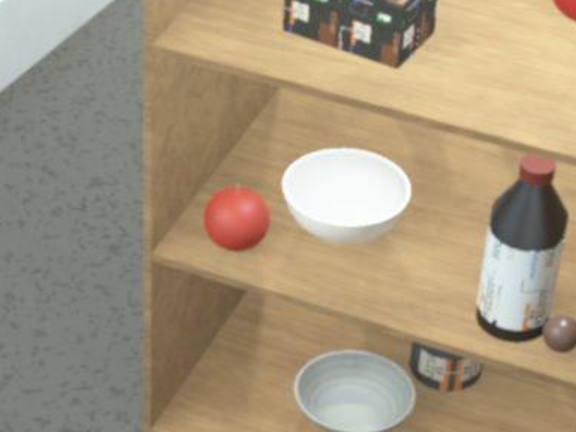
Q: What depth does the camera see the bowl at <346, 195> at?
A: 1.85 m
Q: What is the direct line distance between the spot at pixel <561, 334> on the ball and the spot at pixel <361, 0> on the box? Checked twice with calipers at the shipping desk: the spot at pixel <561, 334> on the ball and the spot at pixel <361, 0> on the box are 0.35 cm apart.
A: 0.35 cm can't be right. It looks like about 0.35 m.
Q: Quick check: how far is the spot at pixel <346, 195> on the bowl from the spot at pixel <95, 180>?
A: 0.51 m
